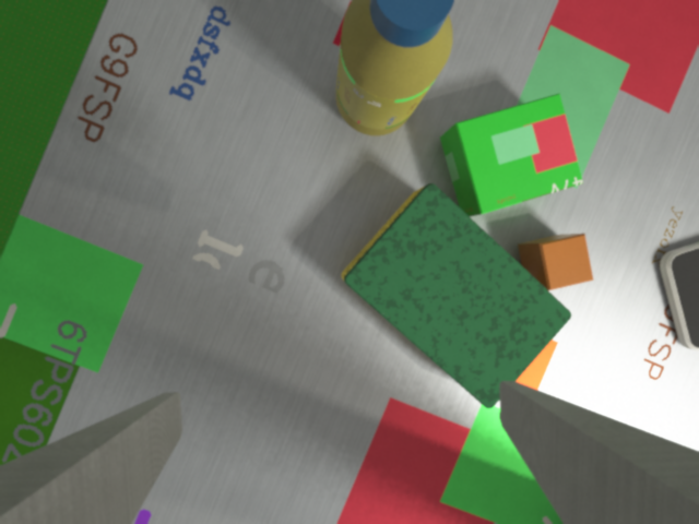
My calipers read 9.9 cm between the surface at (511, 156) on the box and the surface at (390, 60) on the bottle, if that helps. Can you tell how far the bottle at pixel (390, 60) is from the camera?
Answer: About 16.9 cm
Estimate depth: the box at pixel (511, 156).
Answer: About 23 cm
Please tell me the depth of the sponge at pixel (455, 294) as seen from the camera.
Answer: About 22.6 cm
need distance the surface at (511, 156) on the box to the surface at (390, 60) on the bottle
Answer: 9.9 cm
